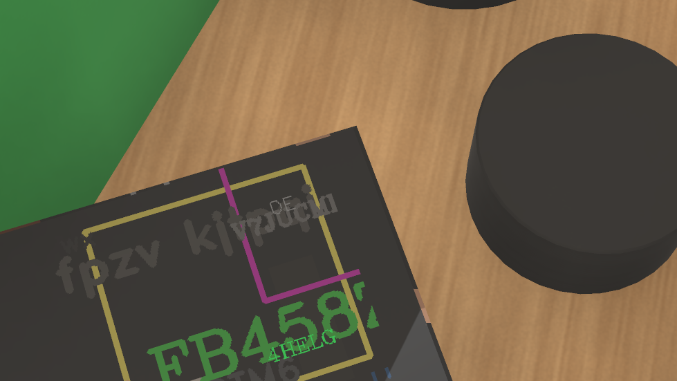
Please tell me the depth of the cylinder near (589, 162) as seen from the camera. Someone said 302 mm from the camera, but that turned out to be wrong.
Around 281 mm.
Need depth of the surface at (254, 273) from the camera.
Looks like 222 mm.
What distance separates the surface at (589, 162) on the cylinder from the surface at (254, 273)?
Somewhere around 87 mm.
